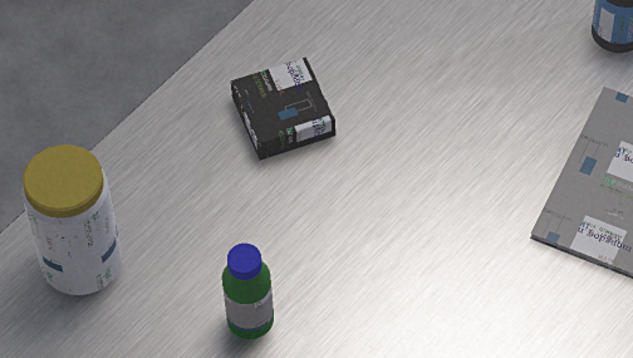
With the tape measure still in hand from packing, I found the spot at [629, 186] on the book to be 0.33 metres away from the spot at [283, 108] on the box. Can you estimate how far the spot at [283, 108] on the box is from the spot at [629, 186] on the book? 0.33 metres.
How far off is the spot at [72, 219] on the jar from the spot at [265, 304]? 0.18 metres.
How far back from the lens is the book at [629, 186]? 1.9 metres.
